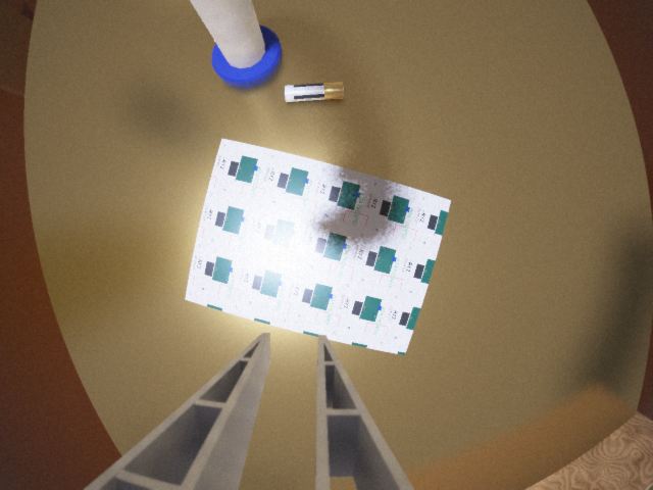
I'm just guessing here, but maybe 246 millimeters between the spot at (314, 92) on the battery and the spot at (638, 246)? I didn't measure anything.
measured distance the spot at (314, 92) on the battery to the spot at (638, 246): 637 millimeters
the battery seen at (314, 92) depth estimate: 343 millimeters
